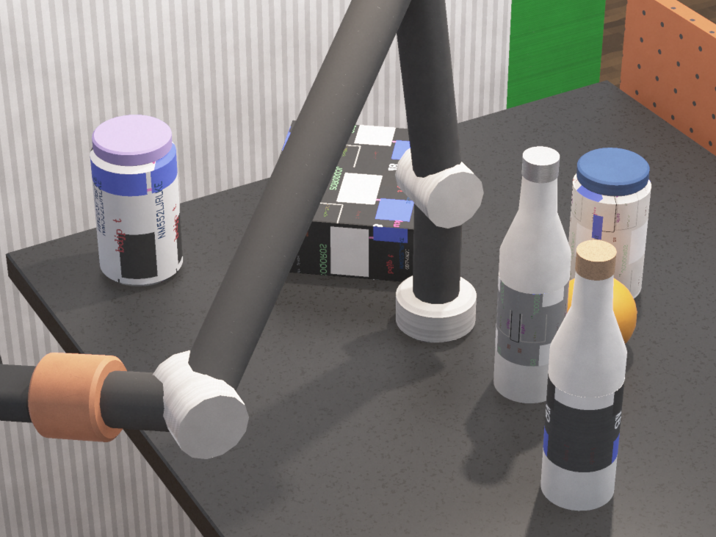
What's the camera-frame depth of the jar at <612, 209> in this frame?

172 centimeters

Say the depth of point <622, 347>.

148 centimeters

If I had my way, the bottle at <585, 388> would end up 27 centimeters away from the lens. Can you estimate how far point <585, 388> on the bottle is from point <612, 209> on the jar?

29 centimeters

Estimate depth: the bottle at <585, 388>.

148 centimeters

